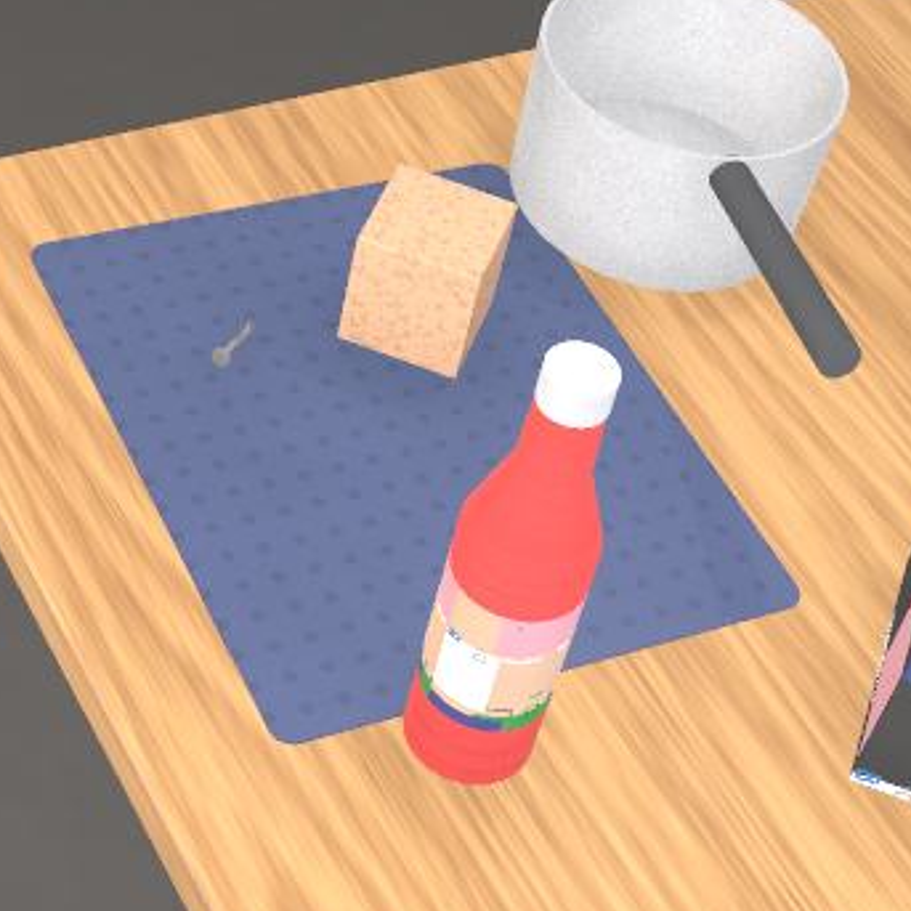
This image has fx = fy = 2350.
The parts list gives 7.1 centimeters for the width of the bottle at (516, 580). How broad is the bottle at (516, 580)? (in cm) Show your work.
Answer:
True size ~ 7.1 cm, as given
No estimate is needed, so the answer is 7.1 cm.
